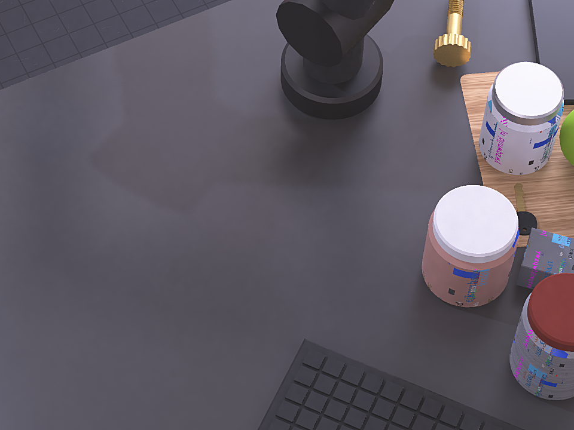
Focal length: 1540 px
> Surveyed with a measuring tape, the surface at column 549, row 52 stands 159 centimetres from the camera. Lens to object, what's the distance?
159 centimetres
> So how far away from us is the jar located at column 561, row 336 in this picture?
~130 centimetres
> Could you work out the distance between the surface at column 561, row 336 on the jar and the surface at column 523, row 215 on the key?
~21 centimetres
